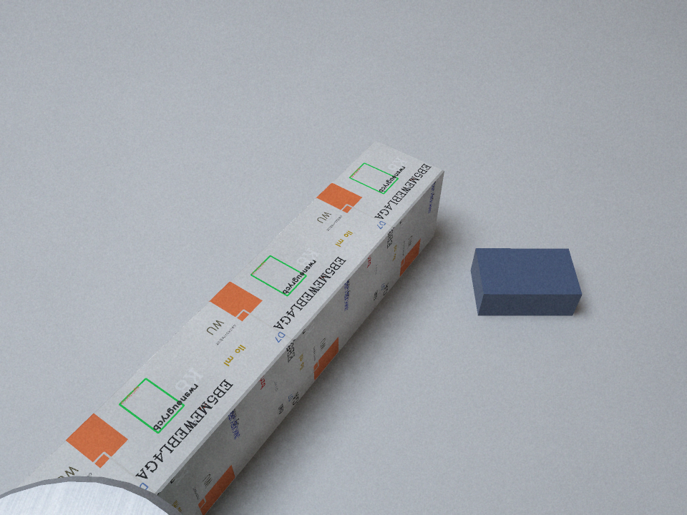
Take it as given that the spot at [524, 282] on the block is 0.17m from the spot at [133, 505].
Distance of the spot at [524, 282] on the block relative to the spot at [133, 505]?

0.17m

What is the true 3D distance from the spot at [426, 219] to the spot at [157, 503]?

about 0.168m

